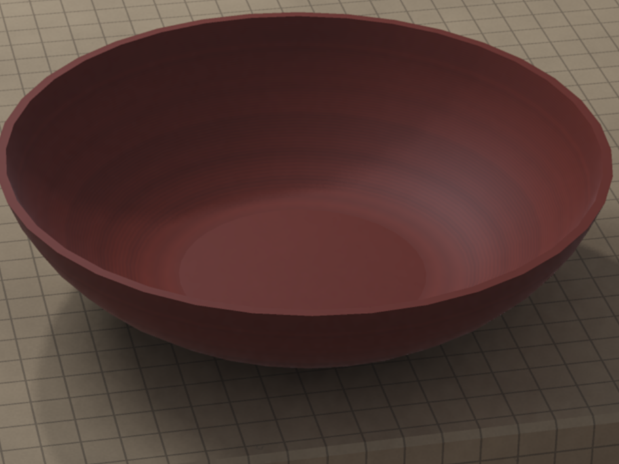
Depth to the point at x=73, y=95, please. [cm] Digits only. 87.3
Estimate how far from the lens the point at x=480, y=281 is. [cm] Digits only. 84.3
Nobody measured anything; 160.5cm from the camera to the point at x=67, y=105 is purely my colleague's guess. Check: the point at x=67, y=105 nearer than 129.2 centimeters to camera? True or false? true
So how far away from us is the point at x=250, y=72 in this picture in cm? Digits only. 90.7
